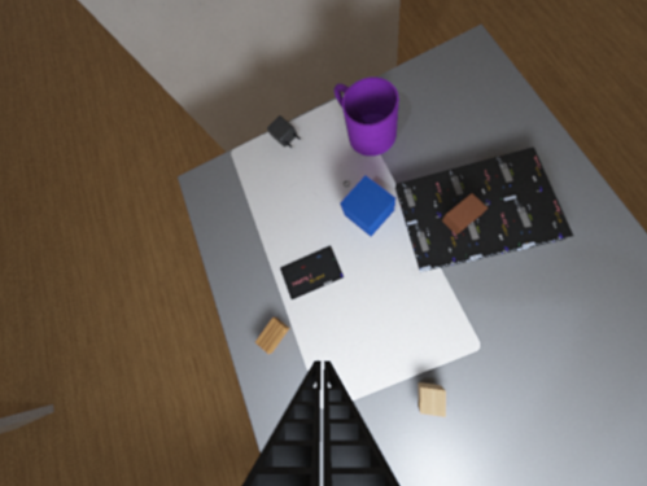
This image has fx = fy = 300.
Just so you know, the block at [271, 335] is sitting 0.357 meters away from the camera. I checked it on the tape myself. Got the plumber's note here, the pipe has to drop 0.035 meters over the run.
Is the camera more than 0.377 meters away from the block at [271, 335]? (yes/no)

No.

